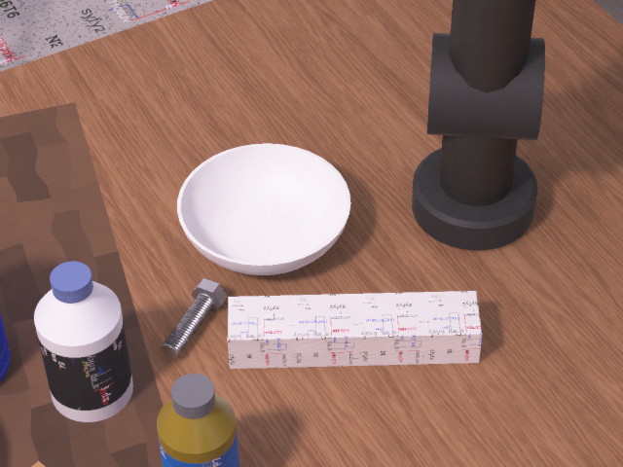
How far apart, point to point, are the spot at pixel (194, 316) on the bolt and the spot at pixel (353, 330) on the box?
13.4 cm
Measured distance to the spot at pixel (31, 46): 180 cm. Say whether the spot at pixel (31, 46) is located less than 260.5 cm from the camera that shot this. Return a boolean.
true
